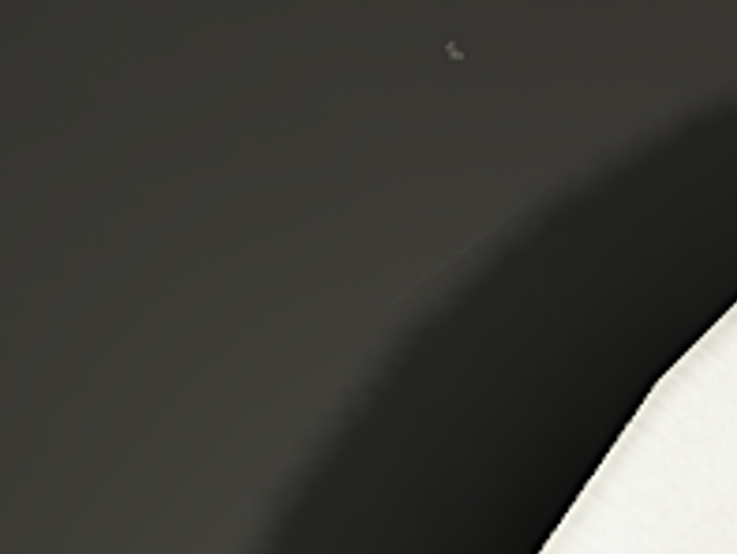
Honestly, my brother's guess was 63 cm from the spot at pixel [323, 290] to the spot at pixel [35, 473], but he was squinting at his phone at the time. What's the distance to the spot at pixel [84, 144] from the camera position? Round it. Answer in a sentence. Seen from the camera, the spot at pixel [84, 144] lies at a depth of 21 cm.
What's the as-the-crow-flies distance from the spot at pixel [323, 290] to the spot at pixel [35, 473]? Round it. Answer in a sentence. The segment joining the spot at pixel [323, 290] and the spot at pixel [35, 473] has a length of 3 cm.
